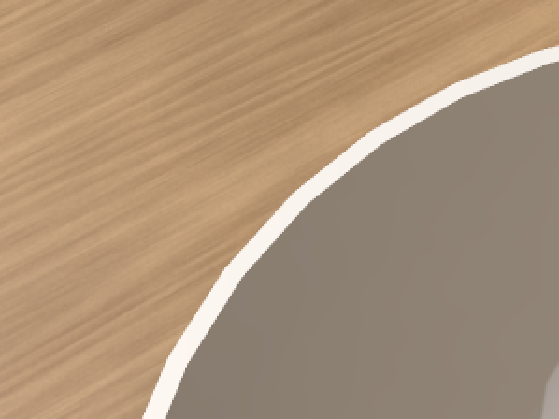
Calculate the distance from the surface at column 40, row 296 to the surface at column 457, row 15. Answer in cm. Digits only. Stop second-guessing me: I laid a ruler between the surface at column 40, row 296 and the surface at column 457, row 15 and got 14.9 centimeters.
14.9

